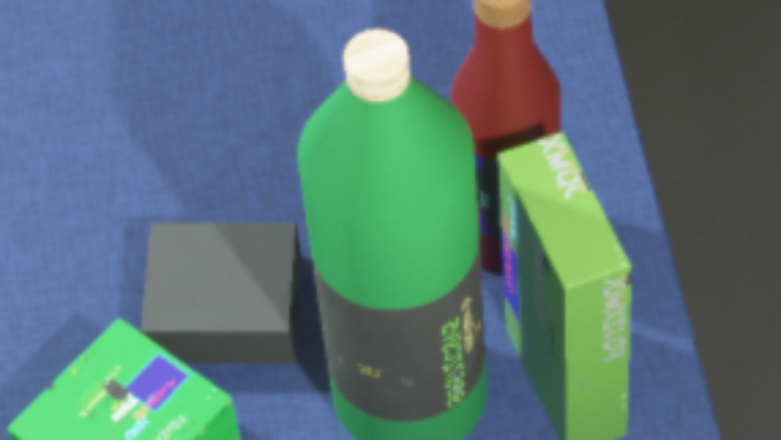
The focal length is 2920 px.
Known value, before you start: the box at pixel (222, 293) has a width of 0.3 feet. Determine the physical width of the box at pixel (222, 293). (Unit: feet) 0.3
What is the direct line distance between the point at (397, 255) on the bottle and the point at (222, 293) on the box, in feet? 0.8
